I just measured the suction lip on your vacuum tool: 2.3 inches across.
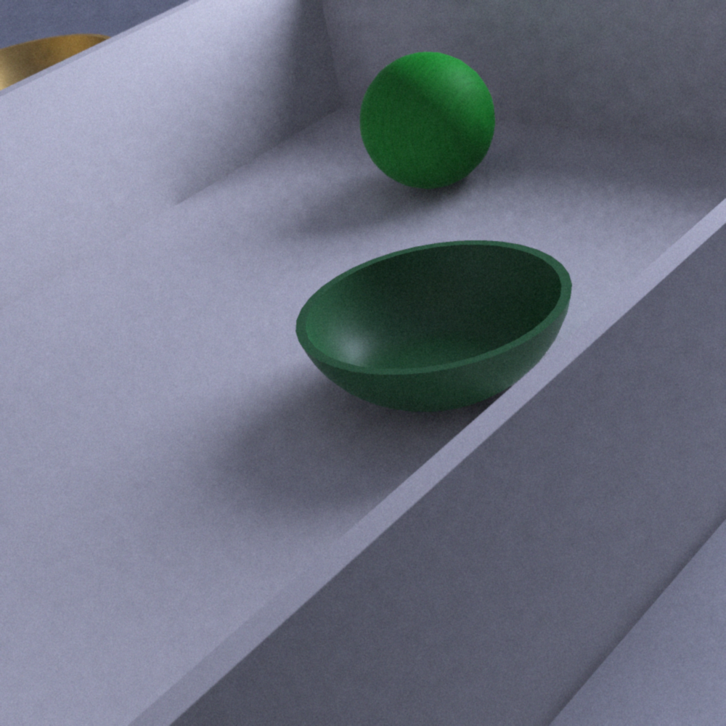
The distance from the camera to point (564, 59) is 23.1 inches.
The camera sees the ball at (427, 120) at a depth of 21.3 inches.
